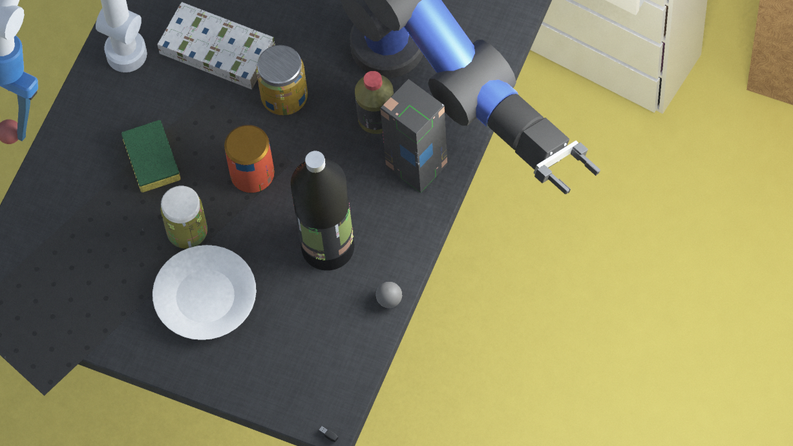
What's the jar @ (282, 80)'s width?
8 cm
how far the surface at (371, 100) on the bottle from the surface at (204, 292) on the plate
42 cm
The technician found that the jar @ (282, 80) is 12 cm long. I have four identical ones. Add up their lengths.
48 cm
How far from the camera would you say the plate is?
437 cm
